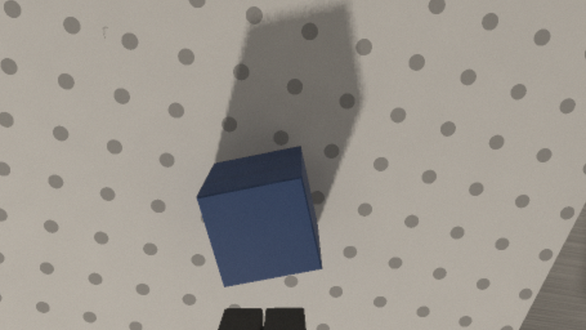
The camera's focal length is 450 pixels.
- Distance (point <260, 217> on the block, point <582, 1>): 12.8 cm
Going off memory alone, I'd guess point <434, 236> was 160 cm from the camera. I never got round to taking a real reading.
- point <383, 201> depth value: 17.2 cm
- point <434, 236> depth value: 17.6 cm
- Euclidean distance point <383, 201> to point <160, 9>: 10.4 cm
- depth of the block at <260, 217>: 13.8 cm
